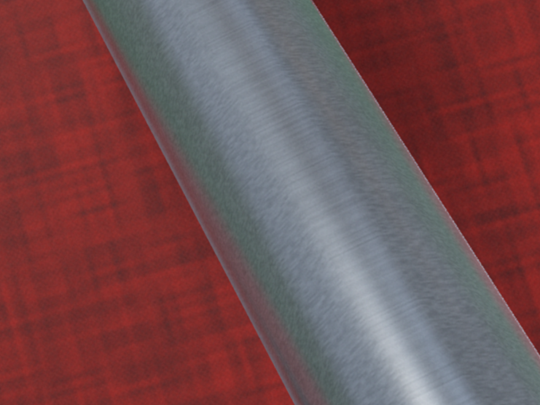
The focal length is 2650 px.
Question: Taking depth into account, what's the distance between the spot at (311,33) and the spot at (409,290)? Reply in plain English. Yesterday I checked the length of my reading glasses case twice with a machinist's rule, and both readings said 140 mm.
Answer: About 85 mm, straight-line.

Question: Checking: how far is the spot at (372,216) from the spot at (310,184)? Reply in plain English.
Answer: It comes to 16 mm.

